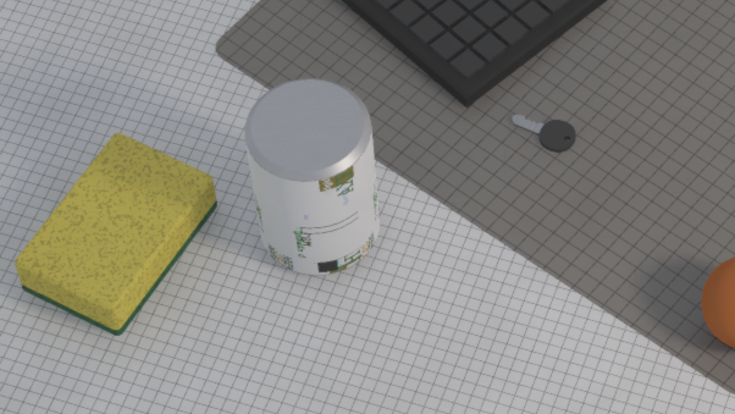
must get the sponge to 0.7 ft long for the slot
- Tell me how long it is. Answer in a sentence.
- The true length of the sponge, not its pixel size, is 0.4 ft.
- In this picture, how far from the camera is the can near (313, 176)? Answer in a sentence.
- The camera sees the can near (313, 176) at a depth of 5.1 ft.
